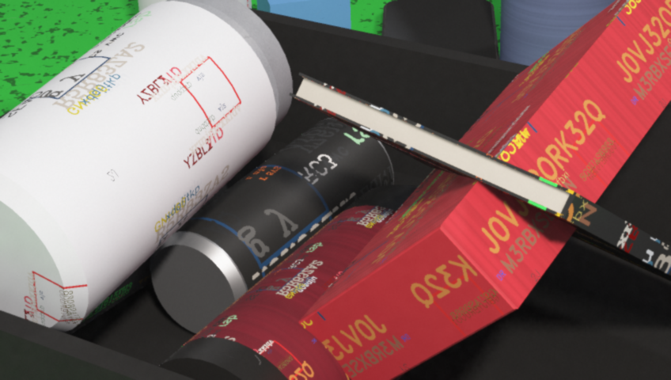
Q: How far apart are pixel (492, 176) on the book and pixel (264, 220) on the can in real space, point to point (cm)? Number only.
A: 17.7
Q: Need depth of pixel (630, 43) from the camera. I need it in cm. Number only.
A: 57.3
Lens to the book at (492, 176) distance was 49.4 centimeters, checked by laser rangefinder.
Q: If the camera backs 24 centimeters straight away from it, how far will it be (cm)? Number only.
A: 73.4
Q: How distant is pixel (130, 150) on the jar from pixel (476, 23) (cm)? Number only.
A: 43.3
